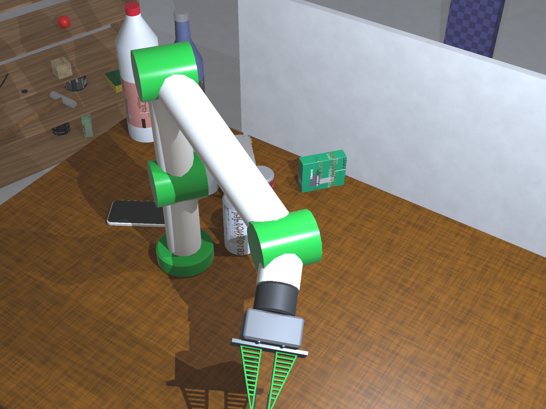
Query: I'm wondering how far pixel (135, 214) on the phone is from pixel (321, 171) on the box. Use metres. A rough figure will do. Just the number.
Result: 0.4
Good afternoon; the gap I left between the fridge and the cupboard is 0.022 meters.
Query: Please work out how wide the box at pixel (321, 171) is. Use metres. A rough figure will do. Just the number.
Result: 0.1
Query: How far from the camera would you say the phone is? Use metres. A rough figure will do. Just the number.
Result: 1.5
